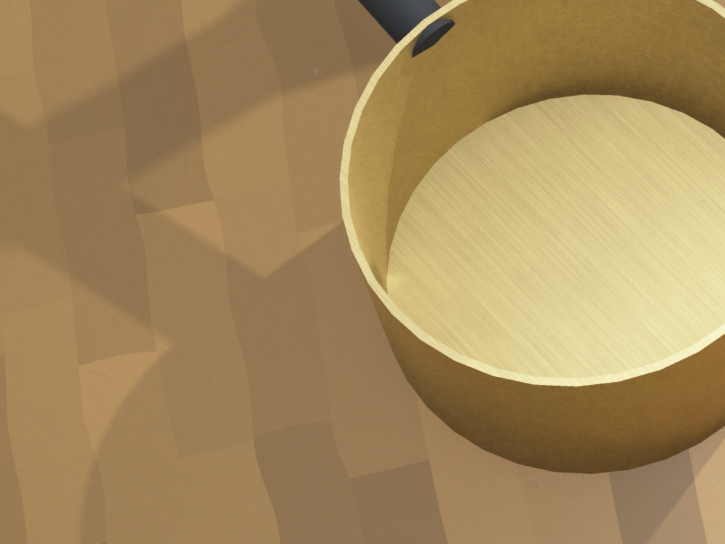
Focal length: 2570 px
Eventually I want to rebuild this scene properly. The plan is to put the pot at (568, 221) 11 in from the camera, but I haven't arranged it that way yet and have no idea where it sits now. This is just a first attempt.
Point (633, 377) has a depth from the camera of 35 in.
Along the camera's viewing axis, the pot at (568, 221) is 40 in out.
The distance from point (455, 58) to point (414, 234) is 3 in.
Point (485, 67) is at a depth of 40 in.
